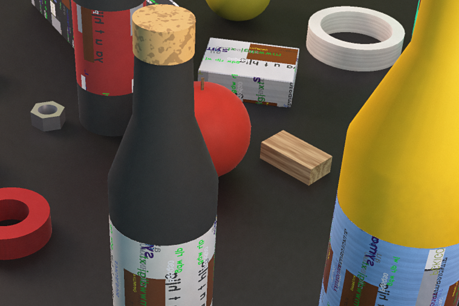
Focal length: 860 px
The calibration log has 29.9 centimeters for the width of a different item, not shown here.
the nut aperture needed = 2.9 centimeters
